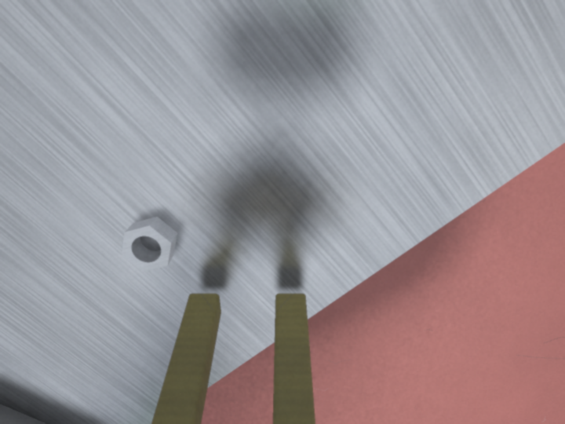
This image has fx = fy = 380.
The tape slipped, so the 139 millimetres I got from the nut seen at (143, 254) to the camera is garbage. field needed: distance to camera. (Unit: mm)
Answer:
About 110 millimetres.
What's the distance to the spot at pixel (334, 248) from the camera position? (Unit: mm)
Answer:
The spot at pixel (334, 248) sits about 112 millimetres away.
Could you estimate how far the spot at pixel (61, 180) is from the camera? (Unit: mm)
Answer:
105 millimetres, roughly.
